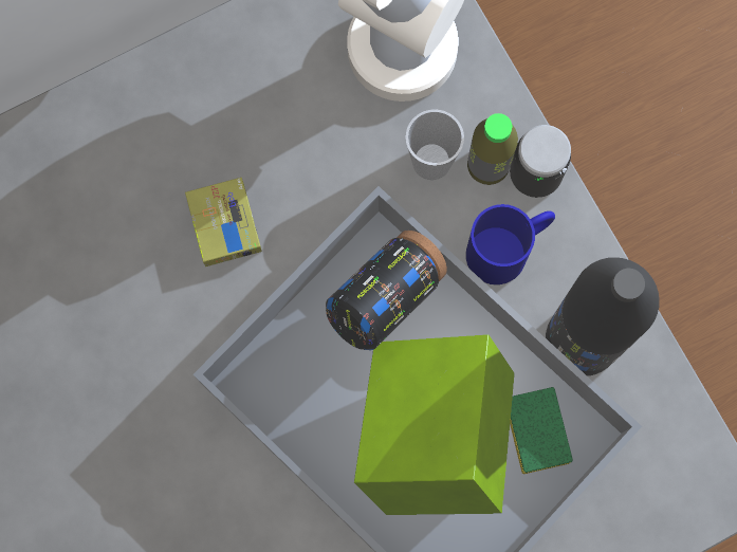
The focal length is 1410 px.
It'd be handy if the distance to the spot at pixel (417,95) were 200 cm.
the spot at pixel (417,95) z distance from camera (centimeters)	170
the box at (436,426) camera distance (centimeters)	148
